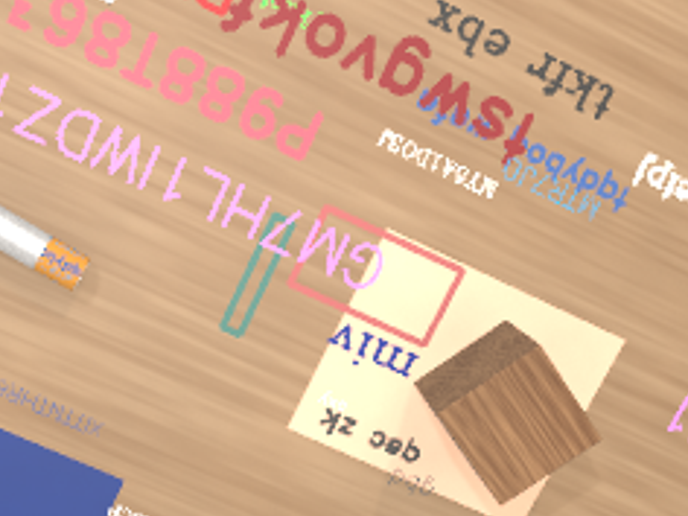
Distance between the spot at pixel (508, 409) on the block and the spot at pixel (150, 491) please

They're about 14.6 centimetres apart.

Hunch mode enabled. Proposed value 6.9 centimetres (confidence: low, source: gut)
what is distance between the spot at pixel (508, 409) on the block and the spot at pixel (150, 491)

~14.6 centimetres

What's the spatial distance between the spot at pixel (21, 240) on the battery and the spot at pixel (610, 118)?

About 22.5 centimetres, straight-line.

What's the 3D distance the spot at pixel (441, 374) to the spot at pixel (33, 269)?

That's roughly 16.3 centimetres.

